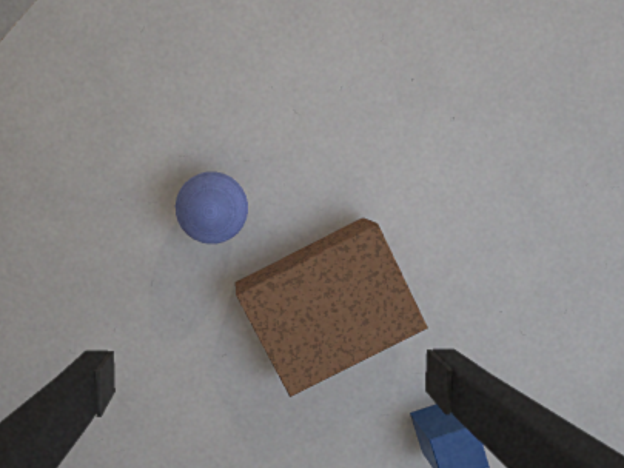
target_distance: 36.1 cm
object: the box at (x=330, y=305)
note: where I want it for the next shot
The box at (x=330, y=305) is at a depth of 32.3 cm.
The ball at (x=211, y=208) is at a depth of 28.1 cm.
